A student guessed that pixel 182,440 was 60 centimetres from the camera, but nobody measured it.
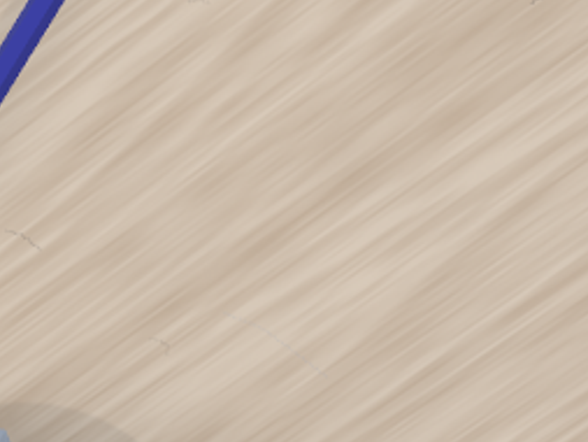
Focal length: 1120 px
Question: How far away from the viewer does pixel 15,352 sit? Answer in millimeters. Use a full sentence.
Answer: Pixel 15,352 is at a depth of 282mm.

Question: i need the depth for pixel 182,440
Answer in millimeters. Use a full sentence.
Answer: The depth of pixel 182,440 is 288mm.

